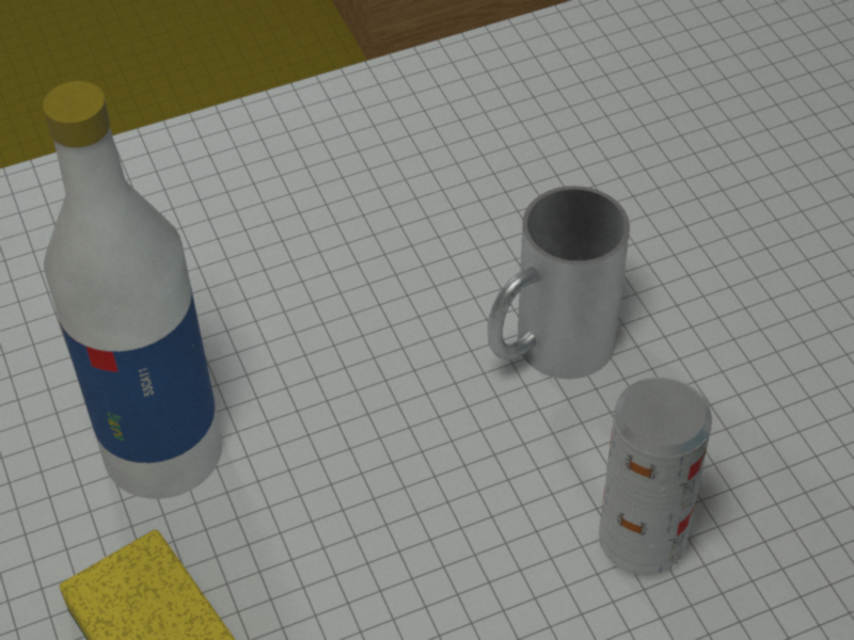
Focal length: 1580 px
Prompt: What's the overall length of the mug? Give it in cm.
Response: about 13 centimetres

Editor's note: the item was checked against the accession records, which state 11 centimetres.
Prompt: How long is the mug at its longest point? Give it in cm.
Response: 11 centimetres

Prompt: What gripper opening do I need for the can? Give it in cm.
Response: about 4 centimetres

